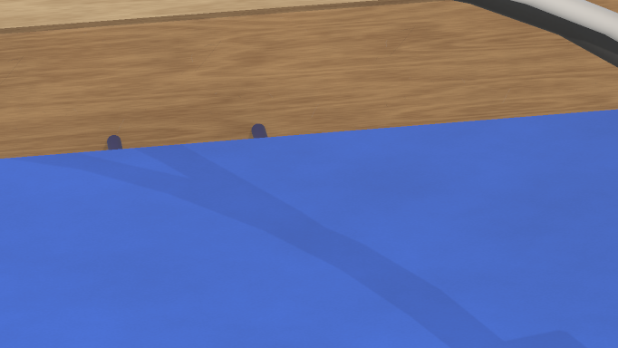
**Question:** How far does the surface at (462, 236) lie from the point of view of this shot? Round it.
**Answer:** approximately 1.14 m

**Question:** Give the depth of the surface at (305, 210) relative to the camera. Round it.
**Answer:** approximately 1.17 m

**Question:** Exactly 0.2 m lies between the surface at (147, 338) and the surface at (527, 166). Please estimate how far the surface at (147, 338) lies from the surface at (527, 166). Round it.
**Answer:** 0.2 m

